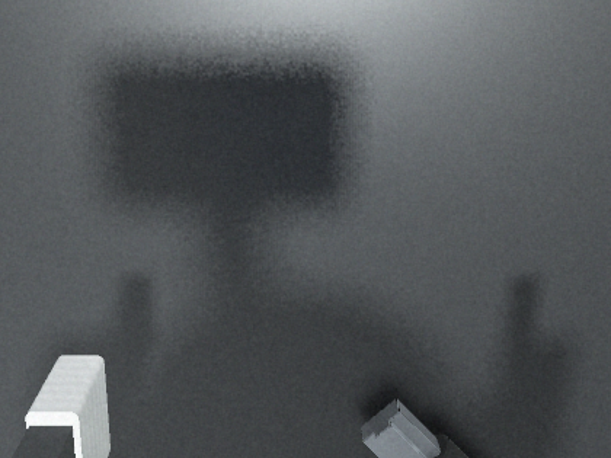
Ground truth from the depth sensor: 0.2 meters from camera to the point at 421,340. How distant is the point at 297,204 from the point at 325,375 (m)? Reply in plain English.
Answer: The vector from the point at 325,375 to the point at 297,204 has a length of 0.043 meters.
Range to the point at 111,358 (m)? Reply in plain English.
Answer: Measured from the camera, the point at 111,358 is 0.199 meters away.
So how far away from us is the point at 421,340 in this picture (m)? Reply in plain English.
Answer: The camera is separated from the point at 421,340 by 0.2 meters.
